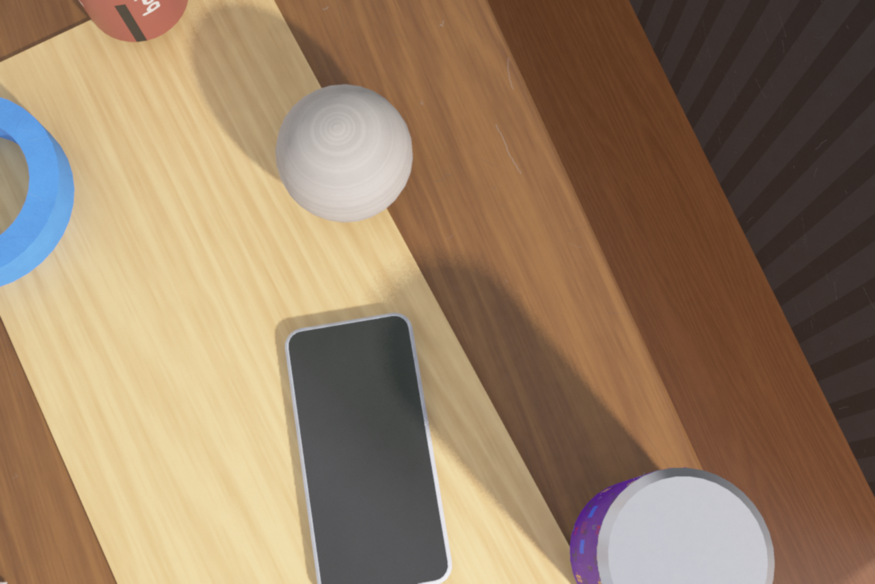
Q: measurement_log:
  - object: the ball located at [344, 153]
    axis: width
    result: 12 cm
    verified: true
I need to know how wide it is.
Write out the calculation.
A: Physical size ≈ 12.0 cm (from the question)
Answer: 12.0 cm
